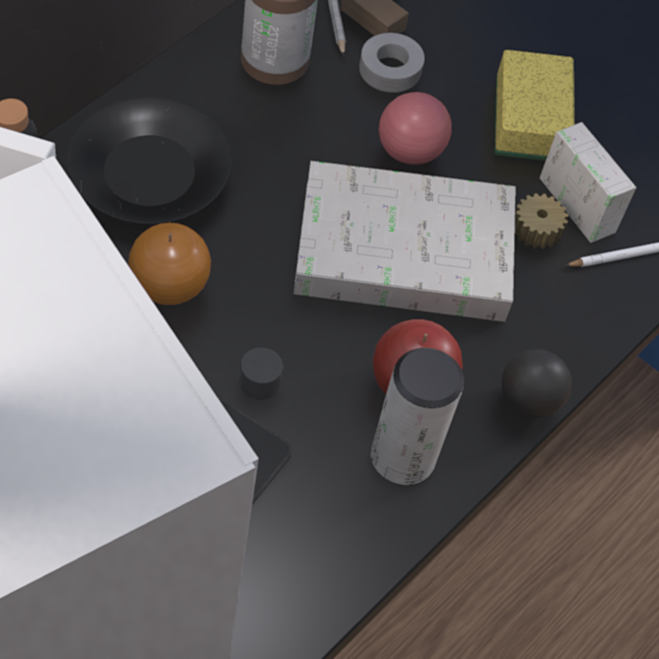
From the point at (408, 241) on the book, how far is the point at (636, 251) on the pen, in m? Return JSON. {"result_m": 0.21}
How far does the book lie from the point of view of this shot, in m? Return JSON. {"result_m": 1.25}
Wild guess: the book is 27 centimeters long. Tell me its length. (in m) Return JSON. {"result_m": 0.19}
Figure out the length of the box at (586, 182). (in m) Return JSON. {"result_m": 0.09}
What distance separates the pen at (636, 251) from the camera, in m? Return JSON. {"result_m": 1.28}
